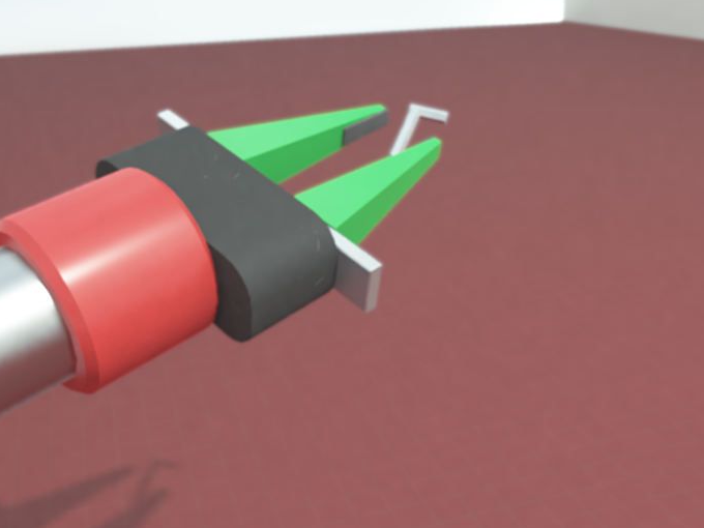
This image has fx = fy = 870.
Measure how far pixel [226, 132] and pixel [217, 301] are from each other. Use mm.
86 millimeters.
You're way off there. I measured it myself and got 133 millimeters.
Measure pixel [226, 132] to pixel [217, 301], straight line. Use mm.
133 millimeters.
